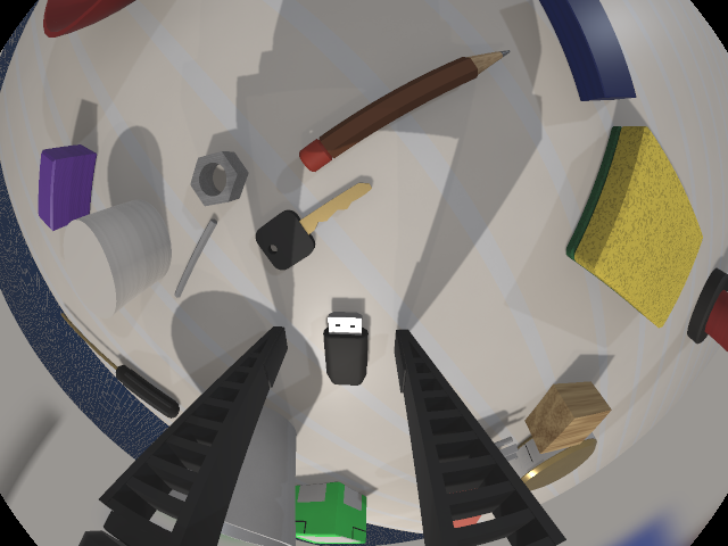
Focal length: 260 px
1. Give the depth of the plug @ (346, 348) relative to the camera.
About 4.4 inches
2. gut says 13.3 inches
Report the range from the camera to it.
About 4.4 inches
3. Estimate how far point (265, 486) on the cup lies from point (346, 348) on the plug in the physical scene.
About 3.4 inches
